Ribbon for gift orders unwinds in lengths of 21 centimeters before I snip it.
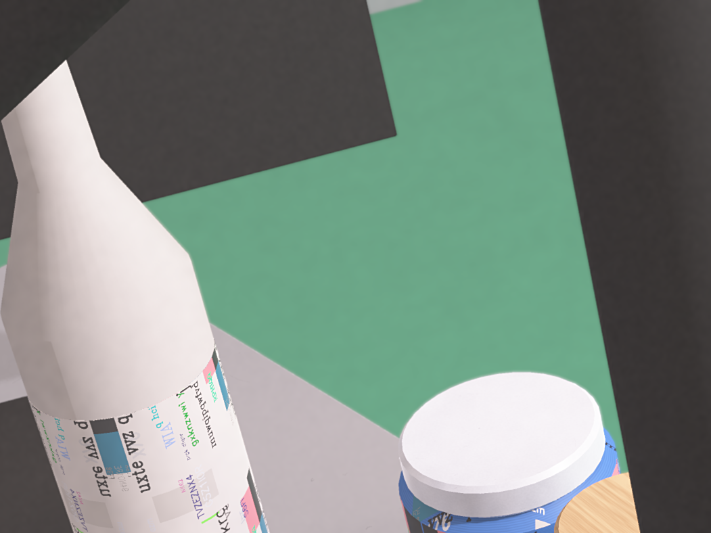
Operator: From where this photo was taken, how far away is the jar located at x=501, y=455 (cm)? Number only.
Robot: 85.4
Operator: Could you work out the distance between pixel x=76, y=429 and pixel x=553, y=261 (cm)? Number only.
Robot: 187.6
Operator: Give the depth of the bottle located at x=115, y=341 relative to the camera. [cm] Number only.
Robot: 83
